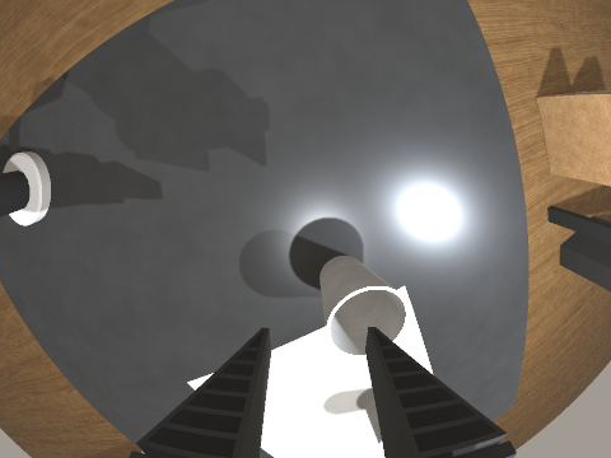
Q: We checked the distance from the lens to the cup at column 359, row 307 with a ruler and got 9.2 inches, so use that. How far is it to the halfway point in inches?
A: 4.6
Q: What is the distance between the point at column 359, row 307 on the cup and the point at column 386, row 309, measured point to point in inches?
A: 1.2
